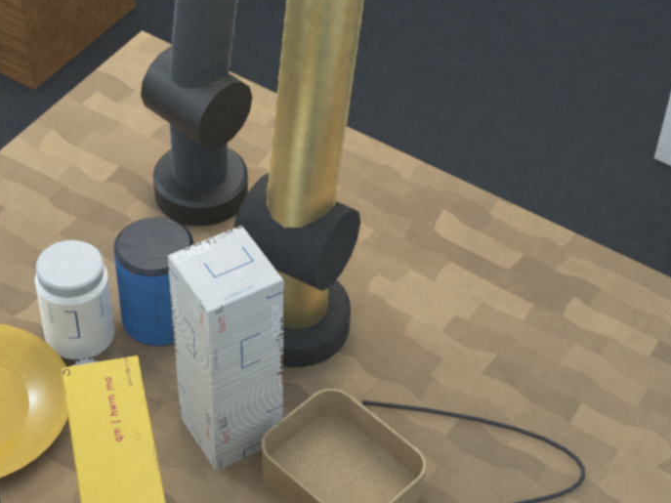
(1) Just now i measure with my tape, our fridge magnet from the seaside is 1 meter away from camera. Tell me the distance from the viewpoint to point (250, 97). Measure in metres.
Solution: 1.5 meters
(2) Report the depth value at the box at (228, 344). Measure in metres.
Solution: 1.25 meters
